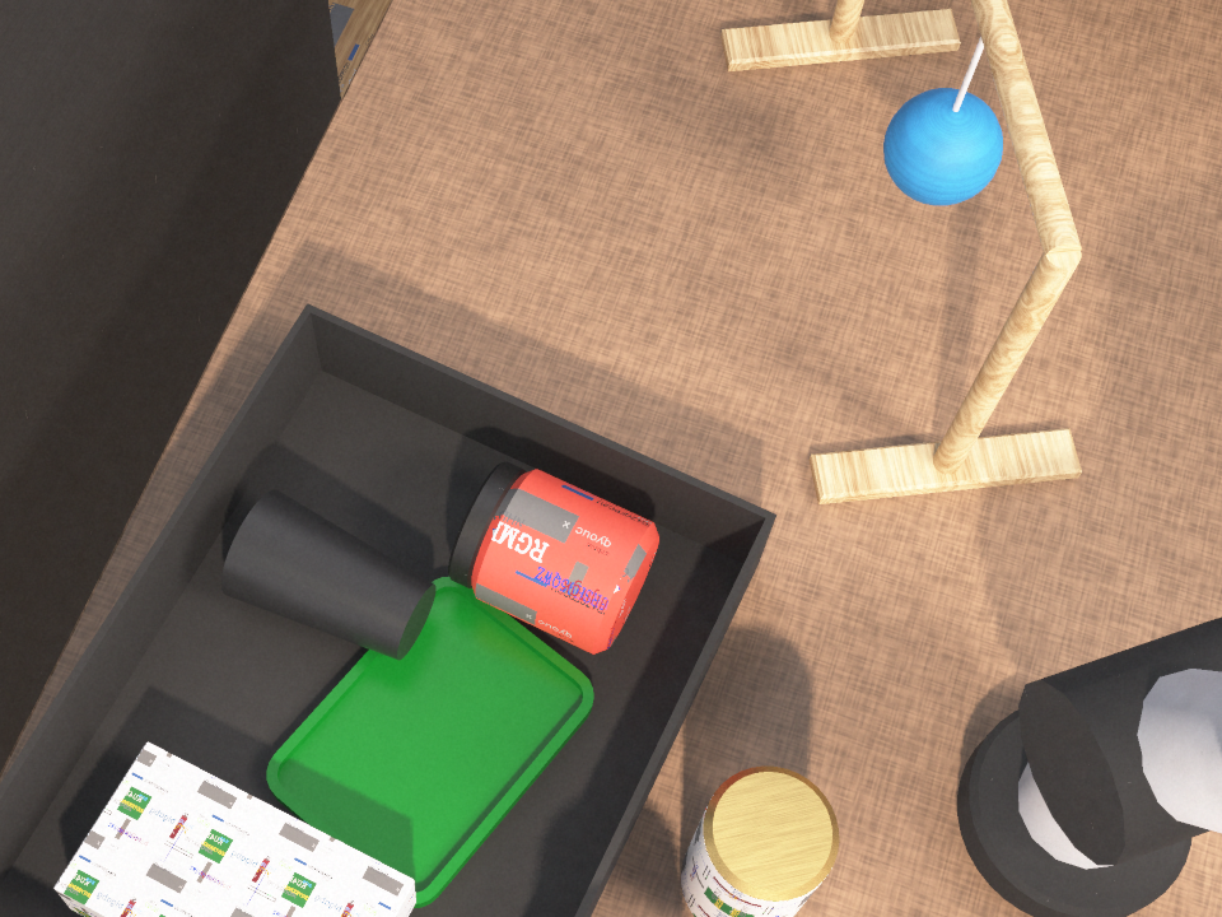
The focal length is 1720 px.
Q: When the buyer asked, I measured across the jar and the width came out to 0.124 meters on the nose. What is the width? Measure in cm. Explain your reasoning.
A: Physical size: about 12.4 cm (your figure)
So the width is 12.4 cm.
